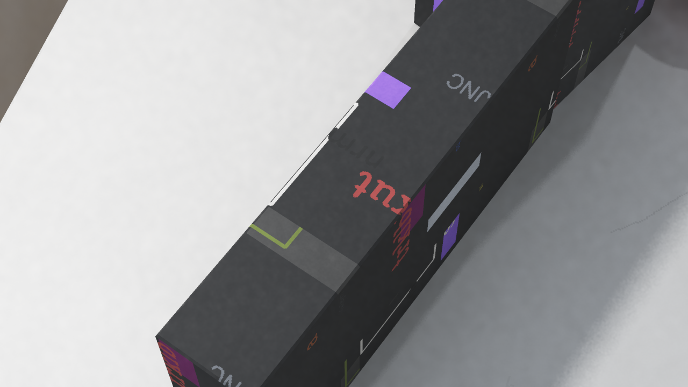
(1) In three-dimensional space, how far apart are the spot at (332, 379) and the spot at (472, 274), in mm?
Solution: It's about 80 mm.
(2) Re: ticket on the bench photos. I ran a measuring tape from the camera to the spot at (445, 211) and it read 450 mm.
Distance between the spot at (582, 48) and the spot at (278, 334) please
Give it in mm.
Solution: Straight line: 193 mm.
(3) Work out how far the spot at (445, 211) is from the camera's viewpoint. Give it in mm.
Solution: The answer is 450 mm.
